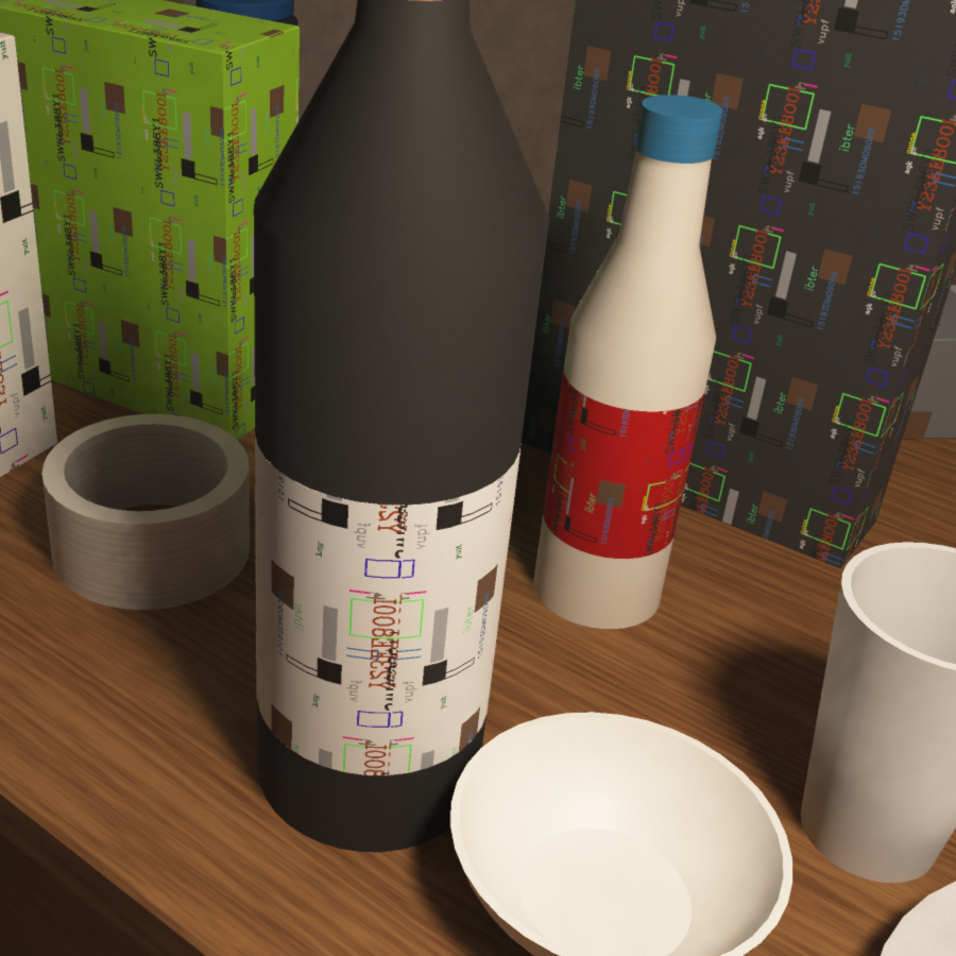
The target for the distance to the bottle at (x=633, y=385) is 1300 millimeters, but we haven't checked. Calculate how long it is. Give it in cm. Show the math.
Depth ≈ 53.4 cm
Opposite edges: (581, 625), (691, 97)
Size in pixels = √((691 - 581)² + (625 - 97)²) = 539 px
Focal length ≈ 1270 px
Real size = depth · size in pixels / focal length = 53.4 · 539 / 1270 = 22.7 cm
